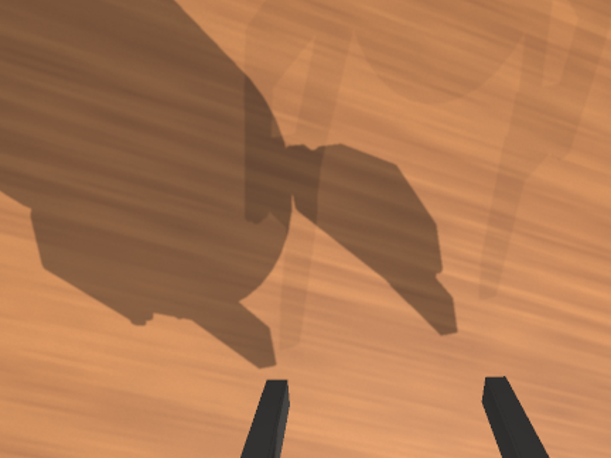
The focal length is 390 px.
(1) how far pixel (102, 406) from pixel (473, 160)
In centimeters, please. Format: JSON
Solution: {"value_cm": 16.1}
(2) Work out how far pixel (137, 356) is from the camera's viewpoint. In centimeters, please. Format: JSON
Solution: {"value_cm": 15}
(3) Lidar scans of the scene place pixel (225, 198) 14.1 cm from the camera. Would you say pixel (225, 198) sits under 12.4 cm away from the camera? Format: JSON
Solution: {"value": false}
